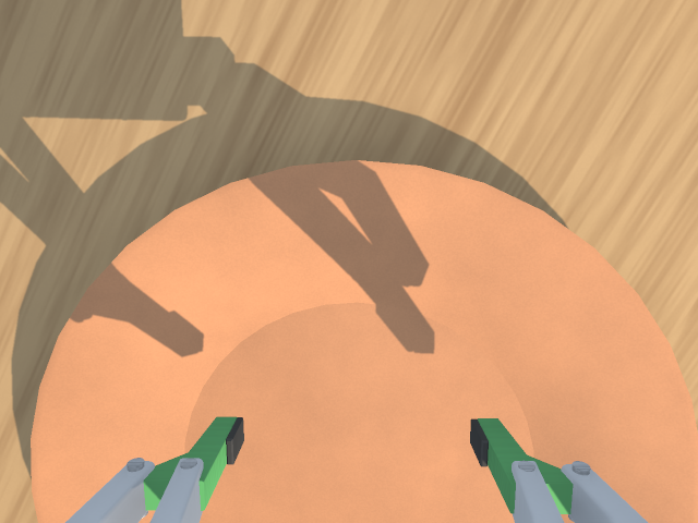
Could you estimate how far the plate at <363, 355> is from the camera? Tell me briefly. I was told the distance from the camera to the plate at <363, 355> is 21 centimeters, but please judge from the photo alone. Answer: 18.4 centimeters from the camera.
